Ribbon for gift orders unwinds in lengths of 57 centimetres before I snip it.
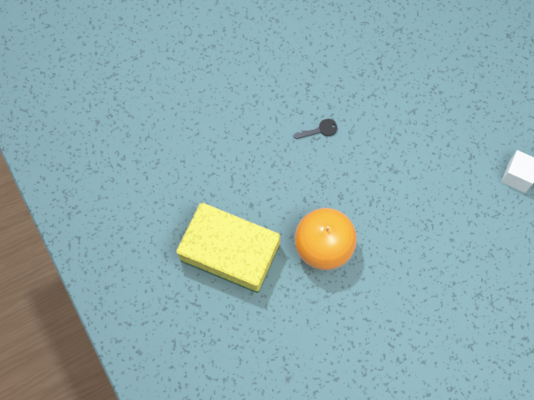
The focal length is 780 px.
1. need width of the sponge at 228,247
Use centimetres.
6.1 centimetres
